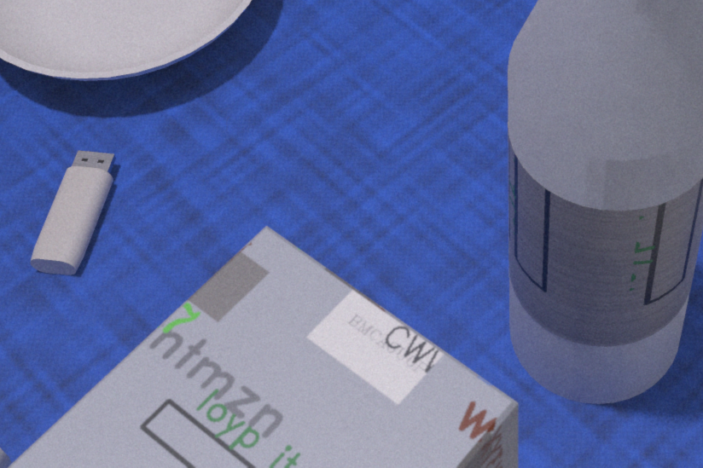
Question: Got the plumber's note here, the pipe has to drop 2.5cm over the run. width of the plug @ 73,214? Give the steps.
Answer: Distance: about 47.2 cm
Opposite edges: (53, 202), (97, 220)
Apparent size = sqrt((97 - 53)^2 + (220 - 202)^2) = 48 px
Focal length: about 1300 px
Real size = distance * apparent size / focal length = 47.2 * 48 / 1300 = 1.7 cm
